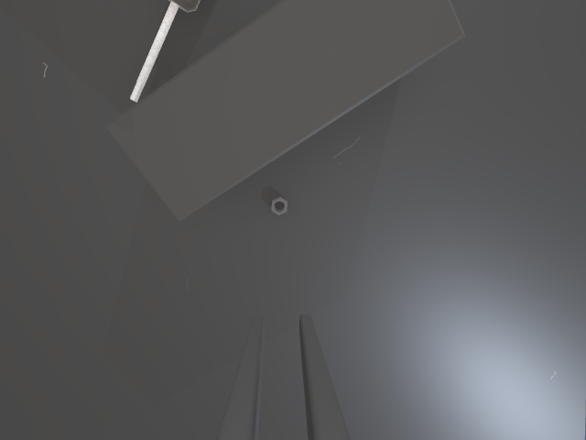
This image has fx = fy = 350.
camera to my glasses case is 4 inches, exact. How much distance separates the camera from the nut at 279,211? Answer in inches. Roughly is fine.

~9 inches.

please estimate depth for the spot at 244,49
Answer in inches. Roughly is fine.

~5 inches.

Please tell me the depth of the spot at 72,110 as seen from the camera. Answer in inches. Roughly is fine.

~8 inches.

